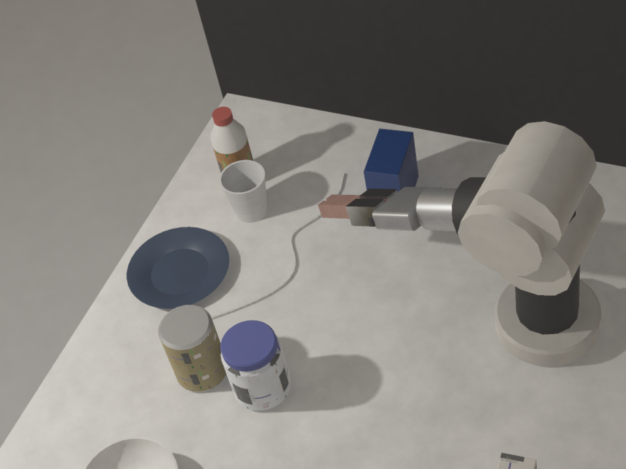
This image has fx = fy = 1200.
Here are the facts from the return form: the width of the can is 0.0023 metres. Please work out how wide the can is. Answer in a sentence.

About 0.07 metres, going by the photo. Is 0.0023 metres a typo?

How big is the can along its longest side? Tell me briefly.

Roughly 0.12 metres at its longest.

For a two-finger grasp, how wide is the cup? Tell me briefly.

Looks like 0.06 metres.

